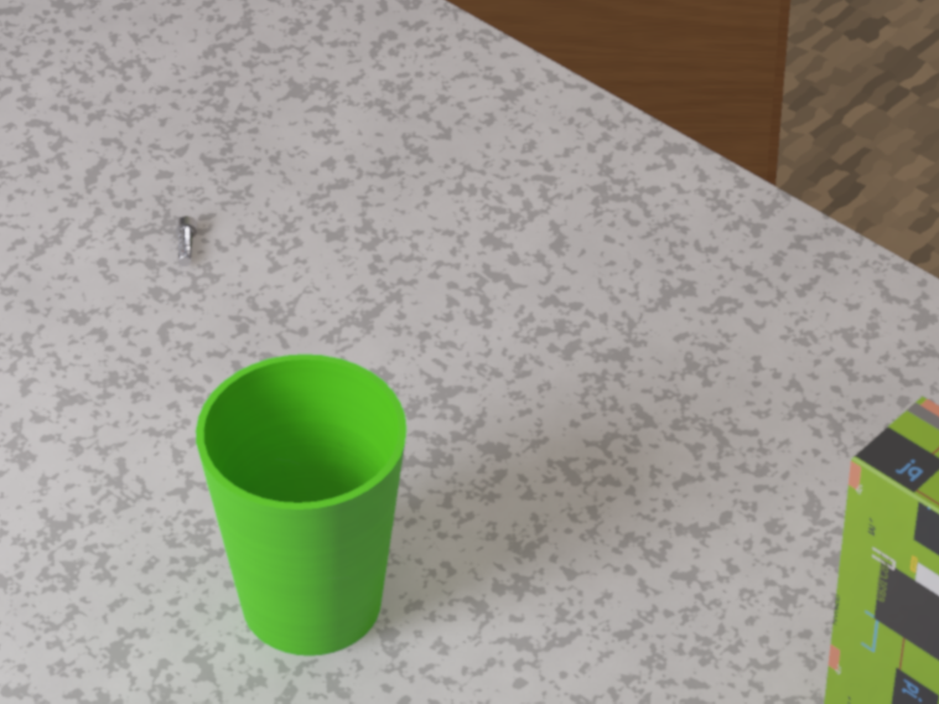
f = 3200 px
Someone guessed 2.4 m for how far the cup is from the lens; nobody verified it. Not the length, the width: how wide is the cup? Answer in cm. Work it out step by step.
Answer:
Depth ~ 116.6 cm
Edges: (209, 490), (393, 517)
Size in the image = sqrt((393 - 209)**2 + (517 - 490)**2) = 186 px
Physical size = depth * size in the image / focal length = 116.6 * 186 / 3200 = 6.8 cm
